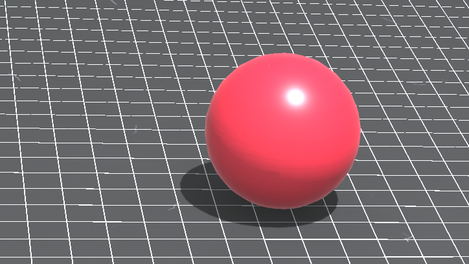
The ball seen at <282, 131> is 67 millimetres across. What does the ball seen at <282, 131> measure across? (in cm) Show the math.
True size: about 6.7 cm (as stated)
There's nothing to calculate: the width is 6.7 cm.
